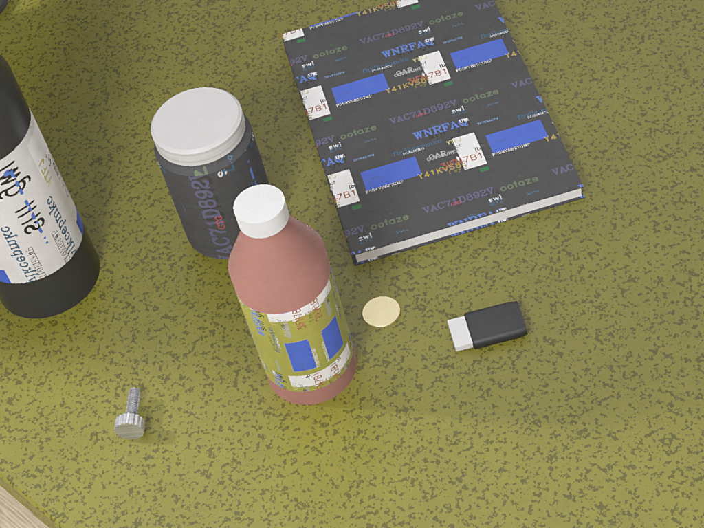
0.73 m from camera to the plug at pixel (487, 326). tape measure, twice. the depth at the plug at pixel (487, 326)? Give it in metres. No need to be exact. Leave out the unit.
0.73
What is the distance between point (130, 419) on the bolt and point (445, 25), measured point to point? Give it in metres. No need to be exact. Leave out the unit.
0.3
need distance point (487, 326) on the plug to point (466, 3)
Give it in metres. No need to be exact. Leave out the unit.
0.24
